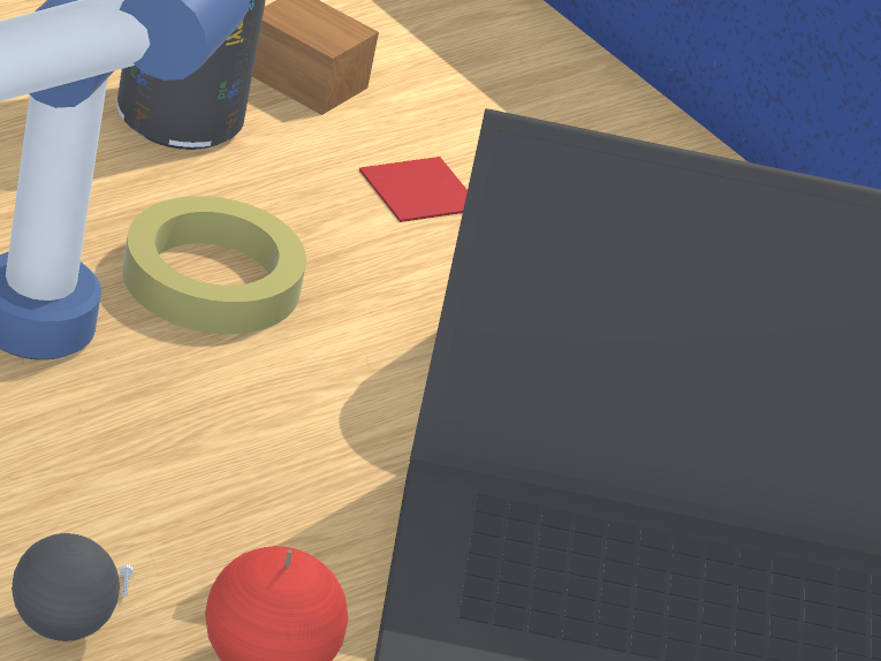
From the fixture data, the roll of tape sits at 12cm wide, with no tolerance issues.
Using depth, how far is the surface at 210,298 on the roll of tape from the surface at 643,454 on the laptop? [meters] 0.31 meters
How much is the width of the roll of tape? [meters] 0.12 meters
